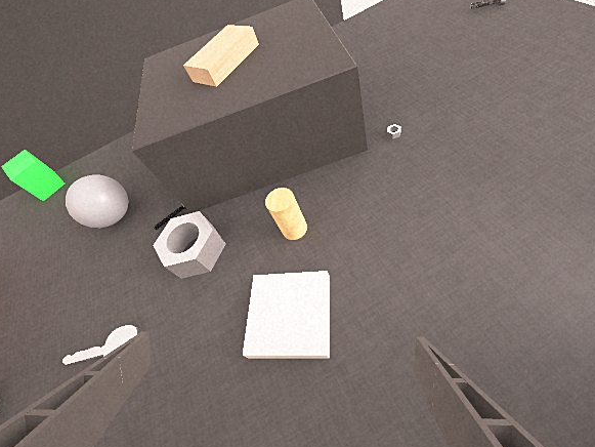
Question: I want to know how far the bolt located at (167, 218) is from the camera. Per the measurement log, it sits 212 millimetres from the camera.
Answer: 212 millimetres

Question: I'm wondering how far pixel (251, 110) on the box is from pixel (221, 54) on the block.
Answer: Approximately 41 millimetres

